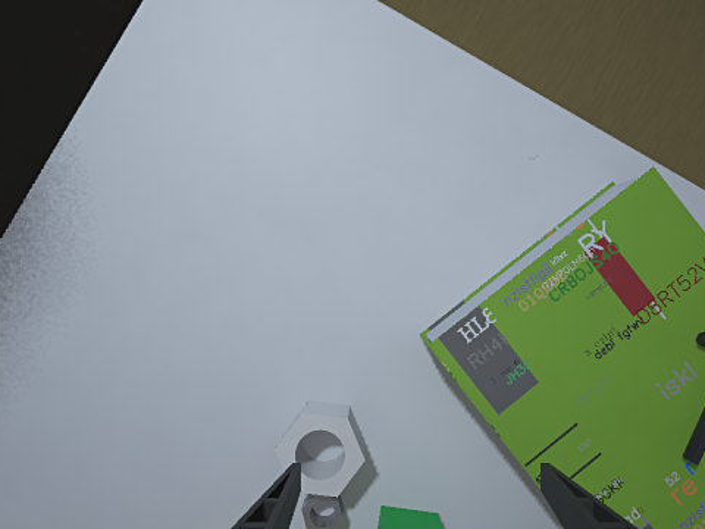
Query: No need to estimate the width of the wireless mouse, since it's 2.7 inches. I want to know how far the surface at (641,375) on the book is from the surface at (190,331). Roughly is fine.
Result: about 9 inches
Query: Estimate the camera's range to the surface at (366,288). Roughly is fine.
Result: about 9 inches
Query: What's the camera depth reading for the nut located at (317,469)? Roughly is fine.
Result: about 9 inches
